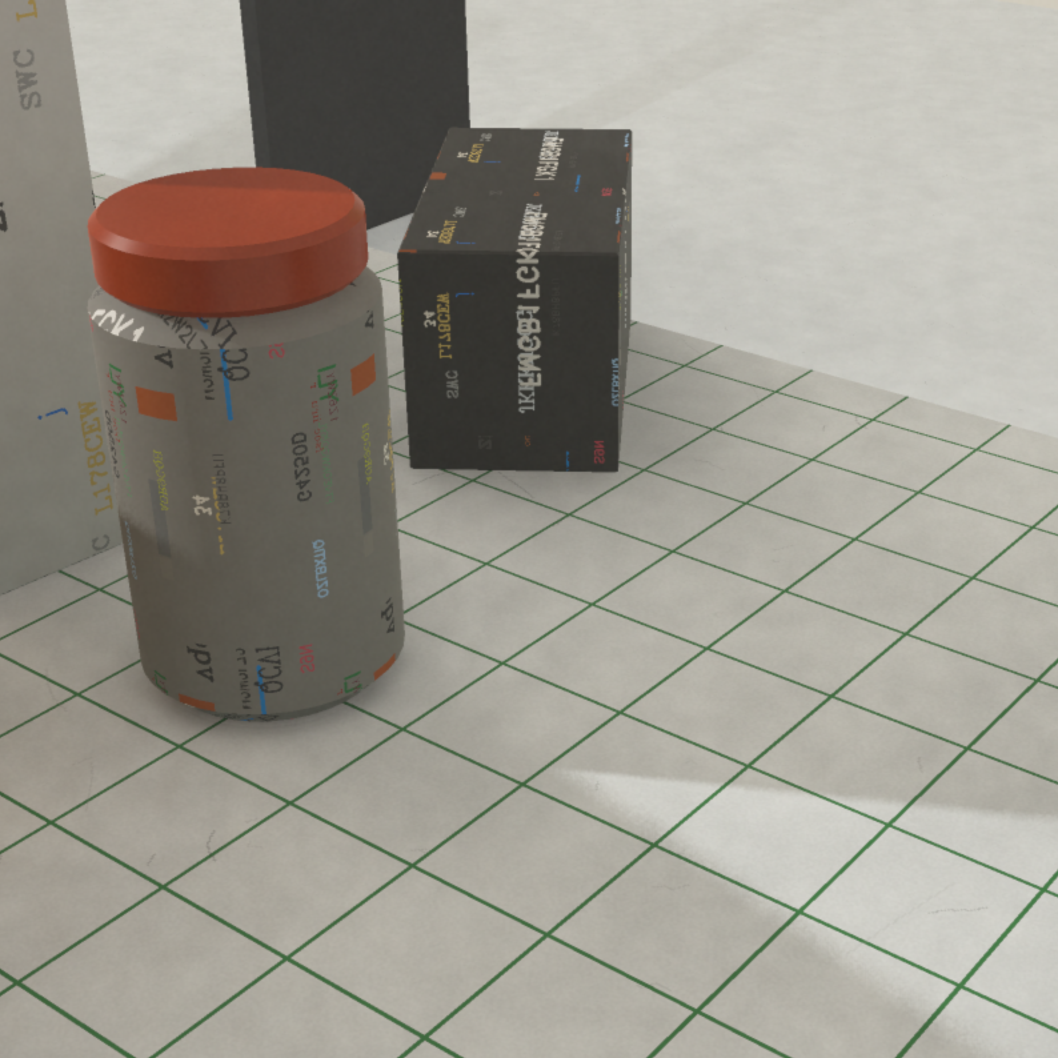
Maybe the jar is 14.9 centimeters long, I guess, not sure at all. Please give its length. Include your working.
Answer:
Distance ≈ 41.1 cm
Edges: (226, 167), (263, 719)
Apparent span = √((263 - 226)² + (719 - 167)²) = 553 px
Focal length ≈ 1830 px
Physical span = distance · apparent span / focal length = 41.1 · 553 / 1830 = 12.4 cm
